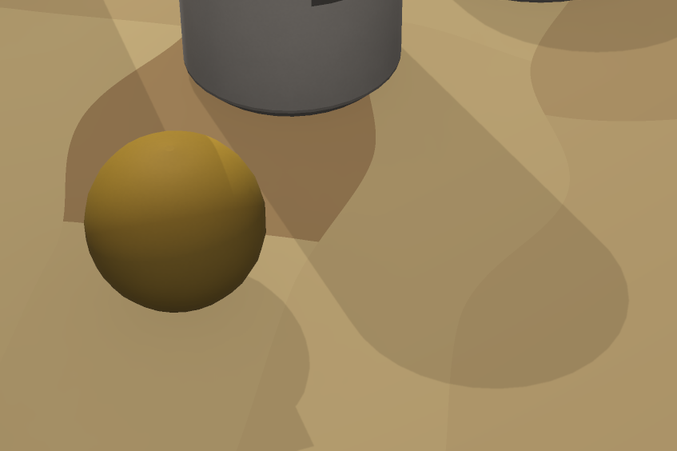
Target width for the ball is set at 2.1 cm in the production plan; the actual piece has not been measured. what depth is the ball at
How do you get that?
Real size ≈ 4.3 cm
Endpoints: (84, 221), (264, 221)
Apparent size = 264 − 84 = 180 px
Focal length ≈ 1630 px
Depth = focal length × real size ÷ apparent size = 1630 × 4.3 ÷ 180 = 38.9 cm
